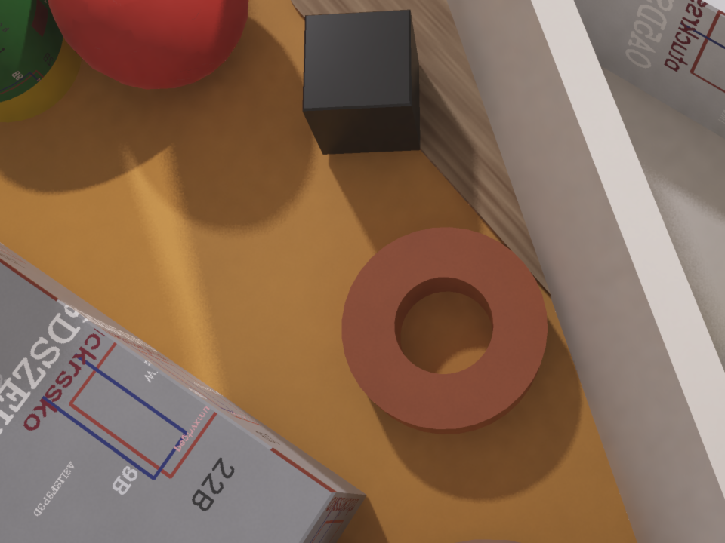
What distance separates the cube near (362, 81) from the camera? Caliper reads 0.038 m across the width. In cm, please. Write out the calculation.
Real span ≈ 3.8 cm (from the question)
Edges: (303, 84), (418, 79)
Span in the image = sqrt((418 - 303)^2 + (84 - 79)^2) = 115 px
Focal length ≈ 830 px
Distance from the camera = focal length * real span / span in the image = 830 * 3.8 / 115 = 27.4 cm
